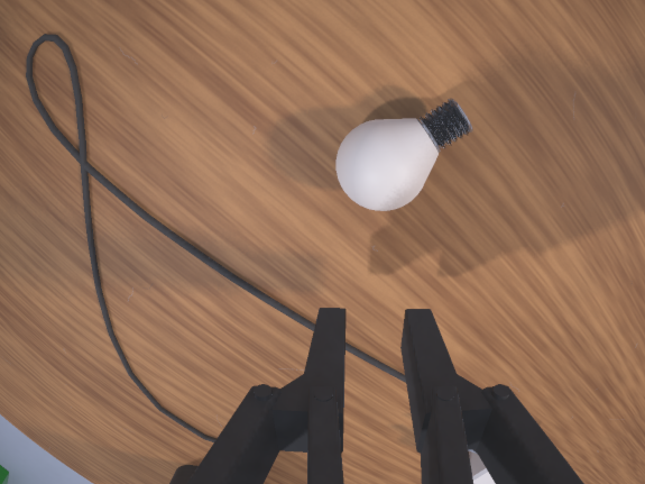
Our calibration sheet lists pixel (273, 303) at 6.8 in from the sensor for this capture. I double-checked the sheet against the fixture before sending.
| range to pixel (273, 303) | 6.8 in |
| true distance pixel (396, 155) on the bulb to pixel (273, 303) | 3.5 in |
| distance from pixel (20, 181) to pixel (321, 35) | 6.5 in |
